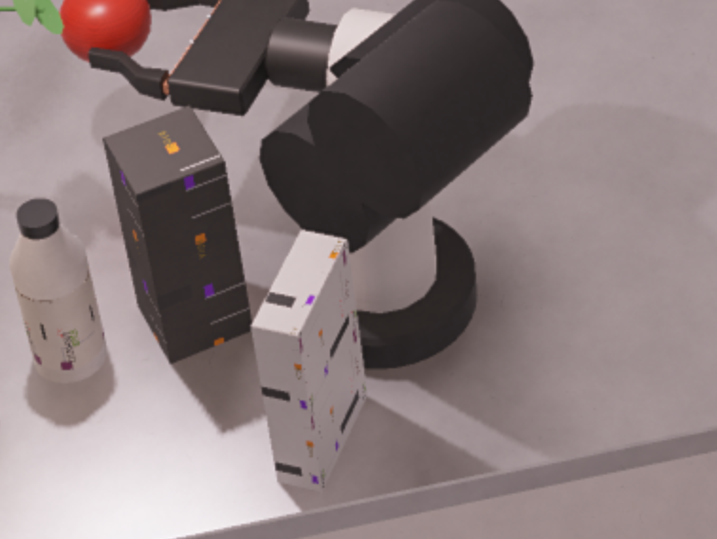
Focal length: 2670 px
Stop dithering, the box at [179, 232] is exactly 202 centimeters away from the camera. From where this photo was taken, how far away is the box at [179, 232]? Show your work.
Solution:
Depth = 202.0 cm (from the question)
Answer: 202.0 cm
